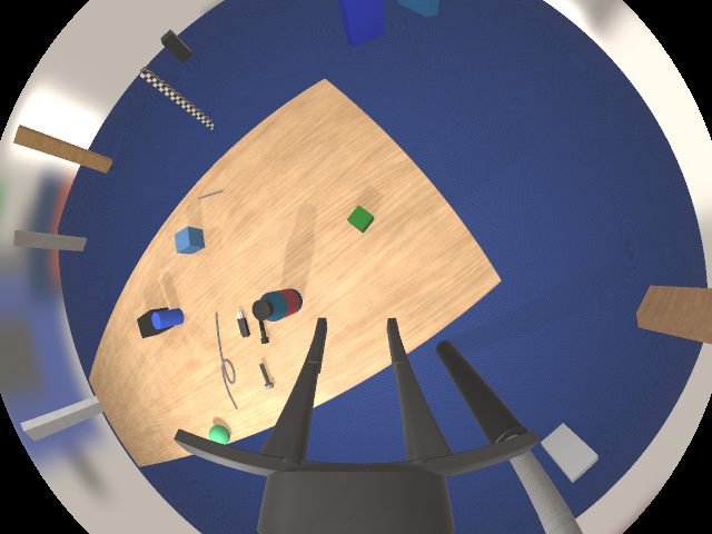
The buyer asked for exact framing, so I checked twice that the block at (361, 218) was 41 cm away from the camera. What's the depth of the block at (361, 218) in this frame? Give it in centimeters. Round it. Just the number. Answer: 41
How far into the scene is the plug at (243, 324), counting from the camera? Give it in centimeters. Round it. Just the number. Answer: 46
